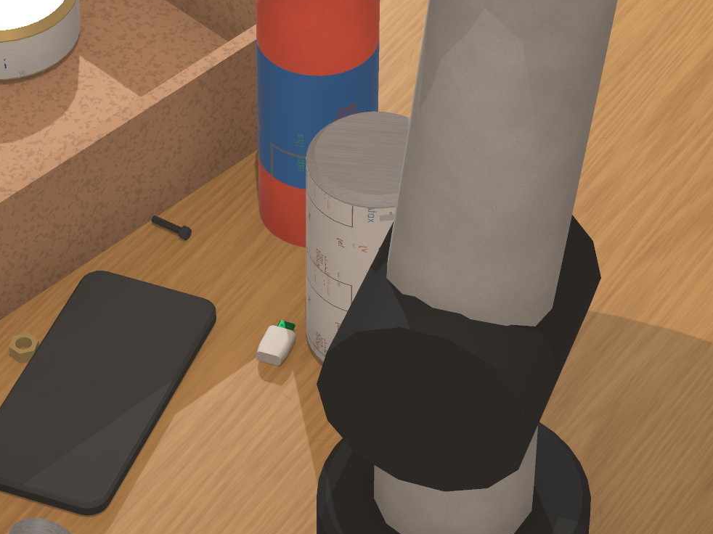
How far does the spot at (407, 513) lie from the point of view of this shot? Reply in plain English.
The depth of the spot at (407, 513) is 1.49 meters.
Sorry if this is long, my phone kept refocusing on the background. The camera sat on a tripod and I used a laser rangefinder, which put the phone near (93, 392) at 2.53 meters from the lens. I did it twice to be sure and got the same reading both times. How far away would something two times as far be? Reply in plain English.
That would be 5.06 meters.
